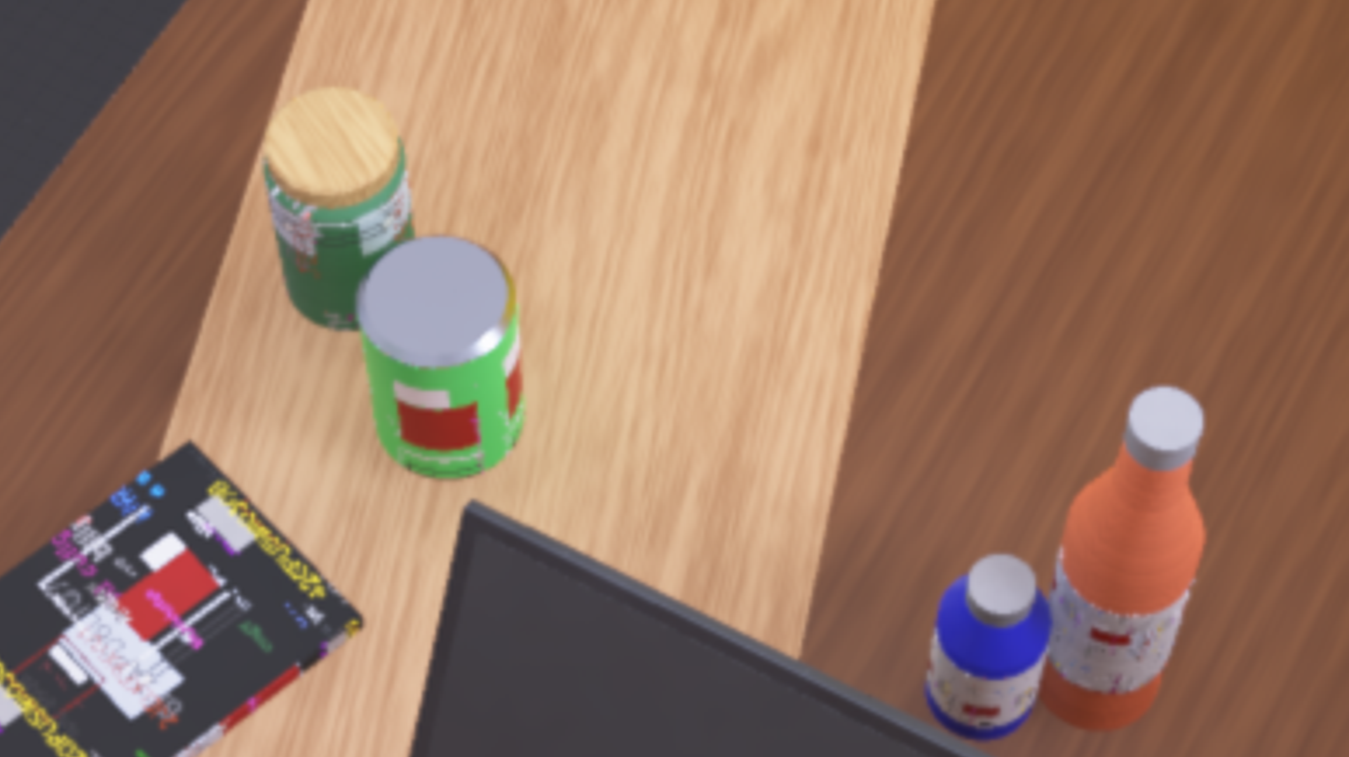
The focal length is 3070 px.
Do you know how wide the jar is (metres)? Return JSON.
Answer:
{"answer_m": 0.06}
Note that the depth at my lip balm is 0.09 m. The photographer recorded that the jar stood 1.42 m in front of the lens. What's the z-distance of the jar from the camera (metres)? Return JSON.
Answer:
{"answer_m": 1.42}
